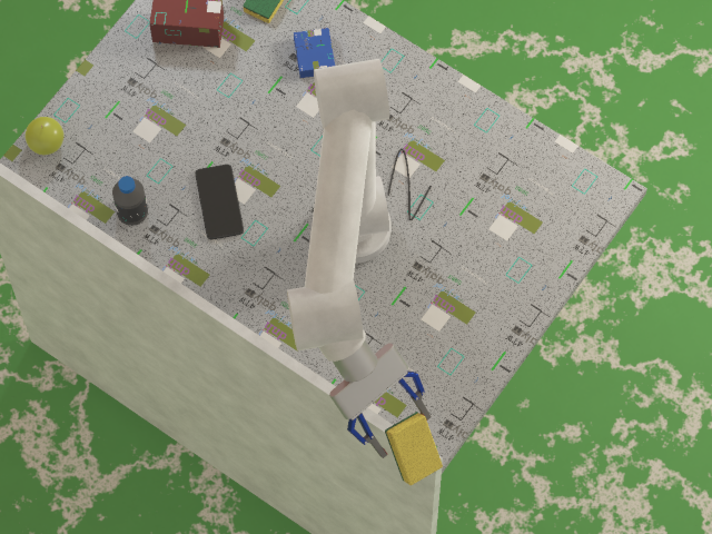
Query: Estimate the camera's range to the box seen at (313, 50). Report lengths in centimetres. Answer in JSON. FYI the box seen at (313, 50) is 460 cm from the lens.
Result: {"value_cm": 460}
